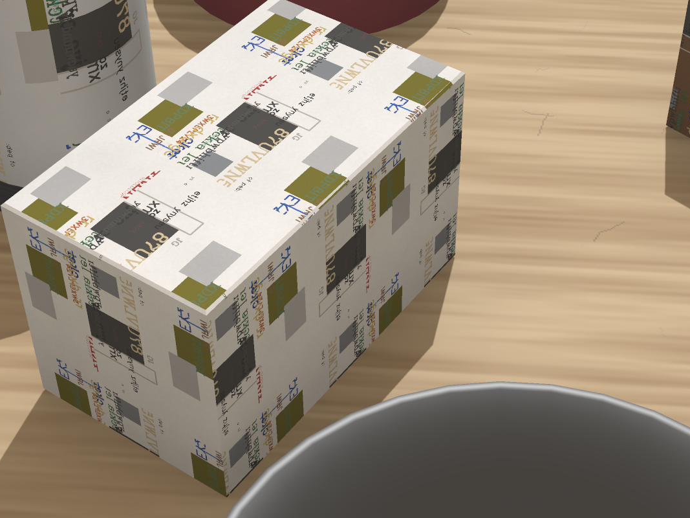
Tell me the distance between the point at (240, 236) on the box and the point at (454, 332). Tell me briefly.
I get 4 inches.

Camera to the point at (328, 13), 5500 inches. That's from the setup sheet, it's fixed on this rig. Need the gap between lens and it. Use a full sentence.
About 21.6 inches, going by the photo. Is 5500 inches a typo?

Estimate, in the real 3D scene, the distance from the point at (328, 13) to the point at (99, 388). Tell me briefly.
Approximately 7.8 inches.

